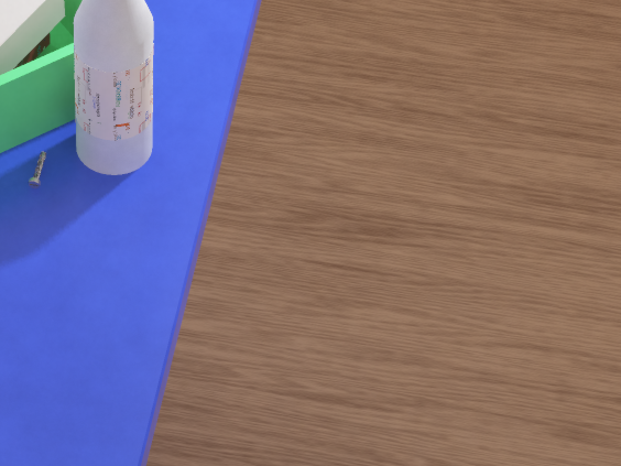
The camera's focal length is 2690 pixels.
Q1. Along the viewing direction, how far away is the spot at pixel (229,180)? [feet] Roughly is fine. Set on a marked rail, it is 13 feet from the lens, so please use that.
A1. 13 feet

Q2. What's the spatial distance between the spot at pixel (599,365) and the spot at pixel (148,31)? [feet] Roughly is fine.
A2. about 4 feet

